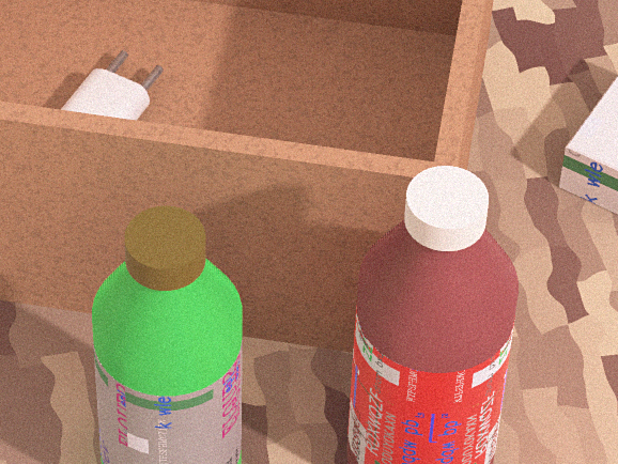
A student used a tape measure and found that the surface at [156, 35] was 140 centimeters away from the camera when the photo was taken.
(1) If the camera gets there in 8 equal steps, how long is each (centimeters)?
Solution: 17.5 centimeters.
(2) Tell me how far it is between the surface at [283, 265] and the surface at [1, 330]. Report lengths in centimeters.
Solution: 15.4 centimeters.
